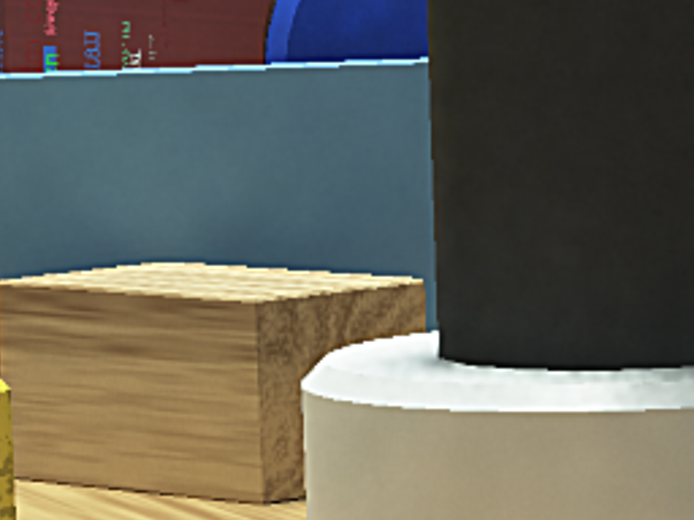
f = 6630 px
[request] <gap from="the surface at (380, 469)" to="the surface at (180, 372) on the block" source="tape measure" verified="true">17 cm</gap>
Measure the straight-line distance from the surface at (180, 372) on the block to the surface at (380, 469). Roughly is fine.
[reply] It comes to 17 cm.
